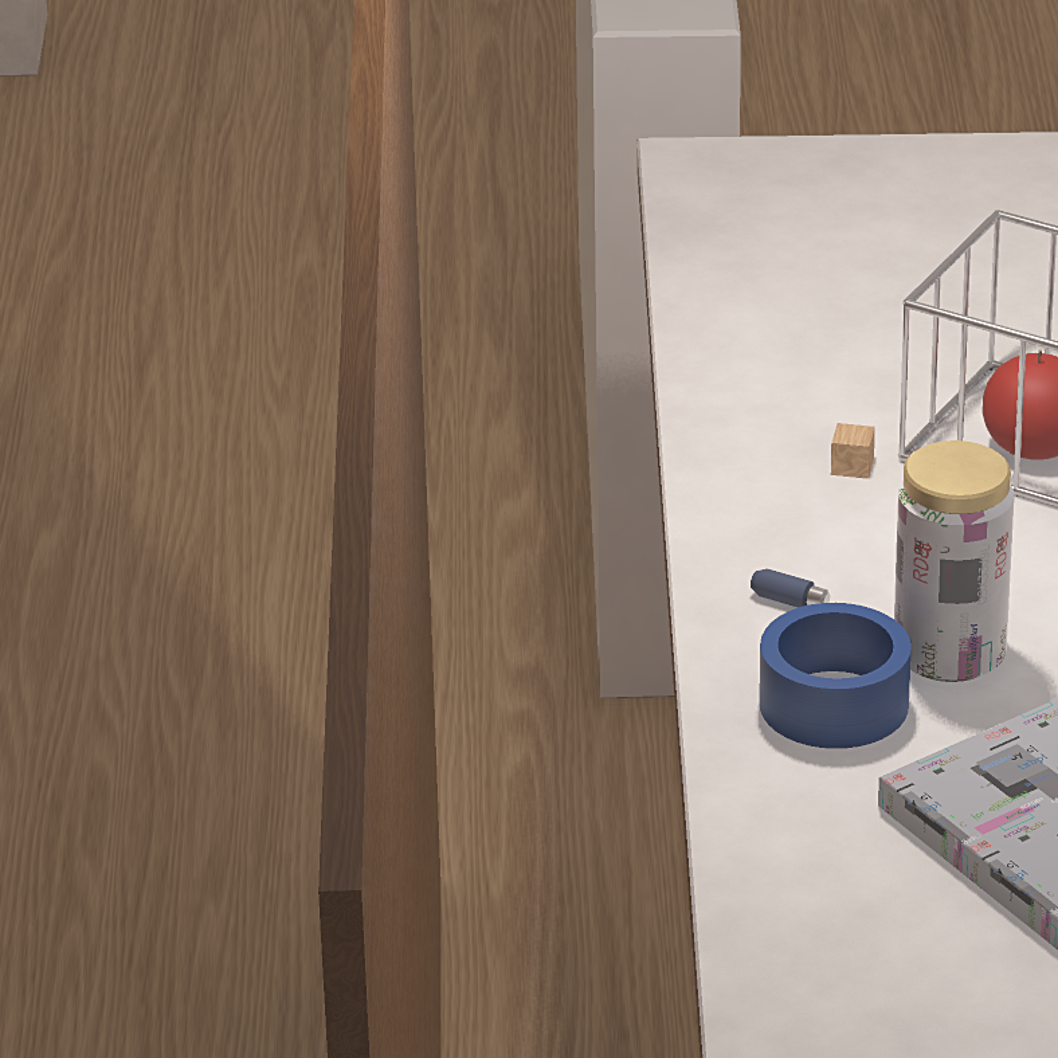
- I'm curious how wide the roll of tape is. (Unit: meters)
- 0.1 metres
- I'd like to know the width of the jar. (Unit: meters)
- 0.08 metres
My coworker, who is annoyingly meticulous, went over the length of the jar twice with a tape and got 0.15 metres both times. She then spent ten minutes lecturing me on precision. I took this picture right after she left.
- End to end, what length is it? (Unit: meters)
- 0.15 metres
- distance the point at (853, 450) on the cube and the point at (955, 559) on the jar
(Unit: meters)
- 0.26 metres
